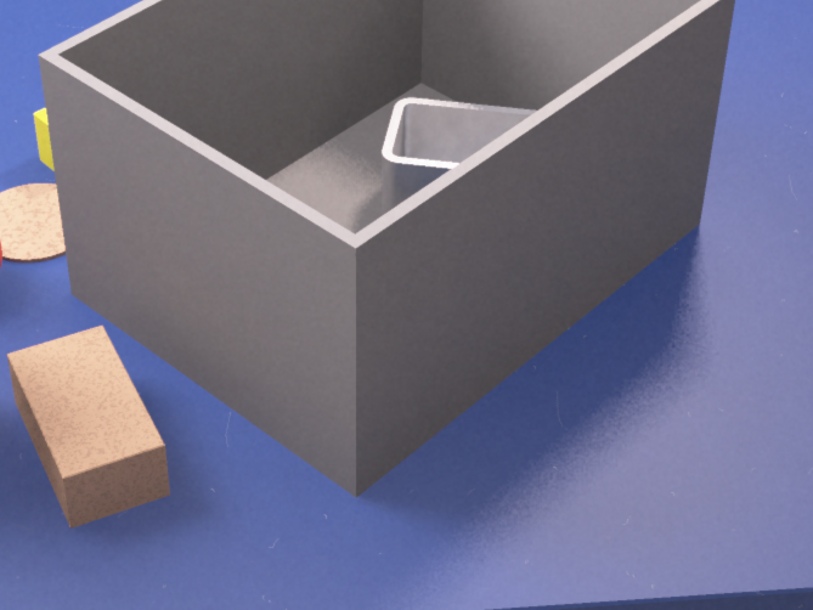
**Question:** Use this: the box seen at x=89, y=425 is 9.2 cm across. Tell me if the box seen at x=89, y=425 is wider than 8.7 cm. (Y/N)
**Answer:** Y

